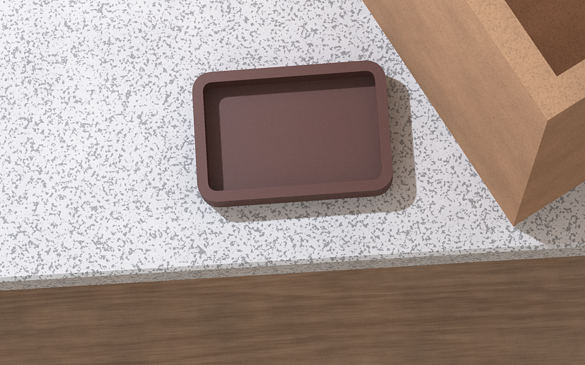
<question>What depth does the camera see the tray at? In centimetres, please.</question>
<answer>It's about 96.3 cm away.</answer>
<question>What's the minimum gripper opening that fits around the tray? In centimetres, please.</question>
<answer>About 6.6 cm across.</answer>
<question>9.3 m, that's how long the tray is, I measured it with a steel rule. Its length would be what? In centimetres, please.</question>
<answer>Roughly 9.3 cm. The 9.3 m figure must have the wrong number or unit.</answer>
